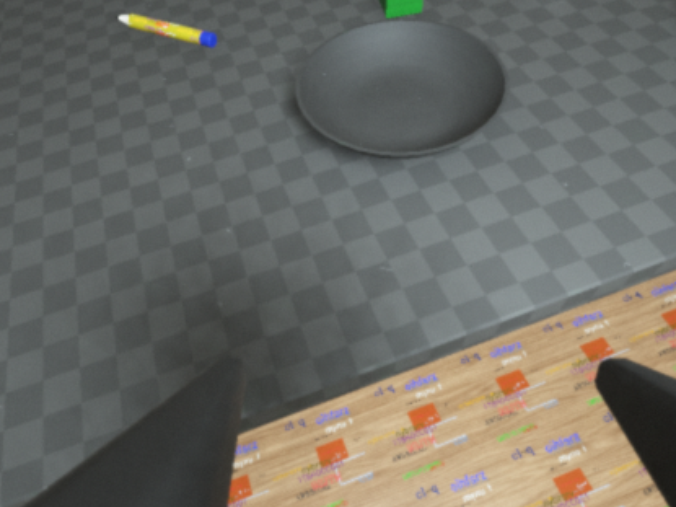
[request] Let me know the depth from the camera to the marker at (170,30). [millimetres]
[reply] 467 mm
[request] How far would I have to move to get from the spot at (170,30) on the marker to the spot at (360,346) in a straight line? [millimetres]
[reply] 371 mm
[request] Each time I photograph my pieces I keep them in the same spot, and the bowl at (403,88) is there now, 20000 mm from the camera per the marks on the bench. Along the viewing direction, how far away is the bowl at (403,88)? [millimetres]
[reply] About 408 mm, going by the photo. Is 20000 mm a typo?
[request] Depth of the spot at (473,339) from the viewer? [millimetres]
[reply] 310 mm
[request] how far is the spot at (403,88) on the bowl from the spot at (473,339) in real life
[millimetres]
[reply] 216 mm
